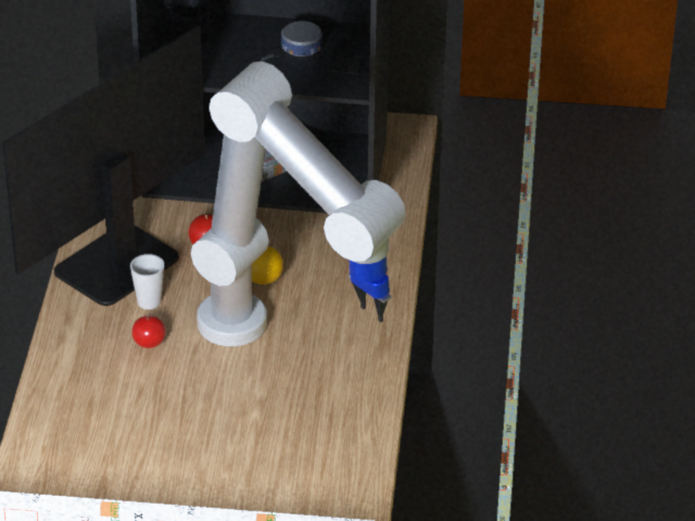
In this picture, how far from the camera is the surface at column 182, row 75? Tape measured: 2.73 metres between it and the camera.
2.73 metres

